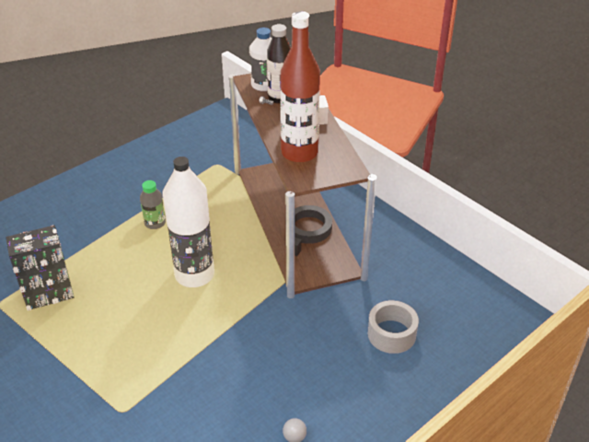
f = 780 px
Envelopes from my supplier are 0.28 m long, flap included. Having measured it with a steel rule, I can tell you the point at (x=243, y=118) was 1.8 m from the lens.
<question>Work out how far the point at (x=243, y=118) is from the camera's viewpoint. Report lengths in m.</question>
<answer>1.8</answer>
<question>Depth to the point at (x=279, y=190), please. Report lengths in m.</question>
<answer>1.59</answer>
